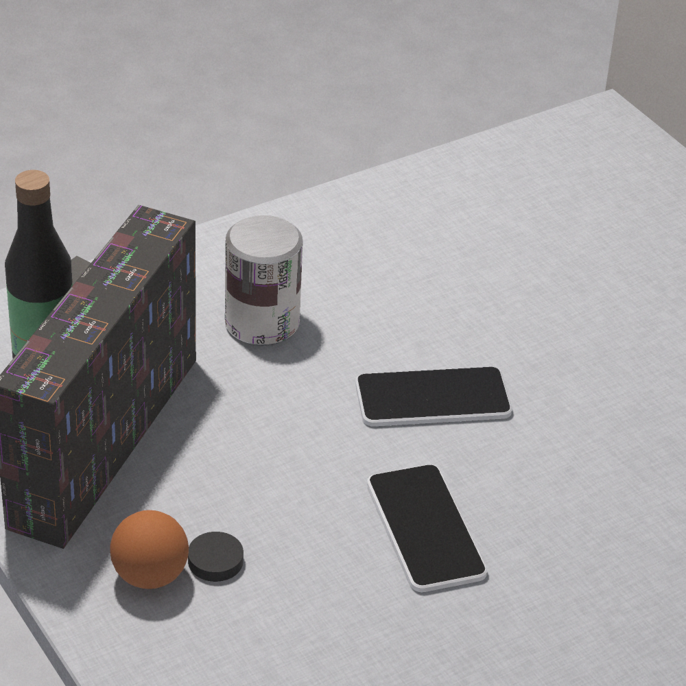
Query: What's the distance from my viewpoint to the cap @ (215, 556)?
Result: 1.73 meters
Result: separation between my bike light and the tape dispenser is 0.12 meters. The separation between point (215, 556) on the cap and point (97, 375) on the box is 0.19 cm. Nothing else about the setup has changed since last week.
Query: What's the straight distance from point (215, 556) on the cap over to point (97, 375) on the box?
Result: 0.19 cm can't be right. It looks like about 0.19 meters.
